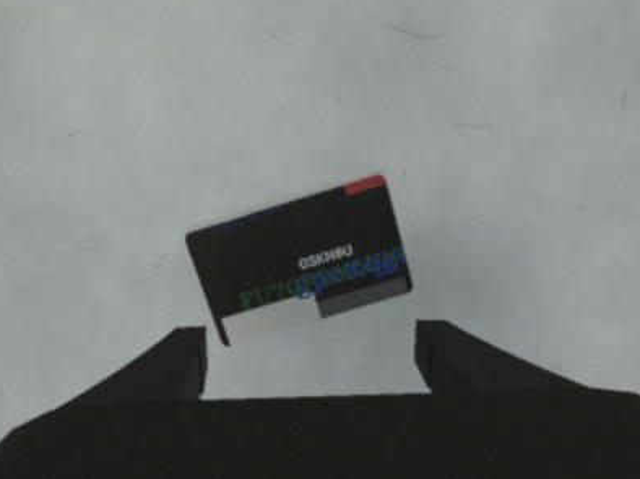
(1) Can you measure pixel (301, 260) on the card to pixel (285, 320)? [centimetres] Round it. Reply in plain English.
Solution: Looks like 3 cm.
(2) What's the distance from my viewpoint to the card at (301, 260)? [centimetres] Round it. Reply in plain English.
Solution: About 26 cm from the camera.
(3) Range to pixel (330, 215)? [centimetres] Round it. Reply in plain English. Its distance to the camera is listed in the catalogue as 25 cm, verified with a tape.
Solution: 25 cm.
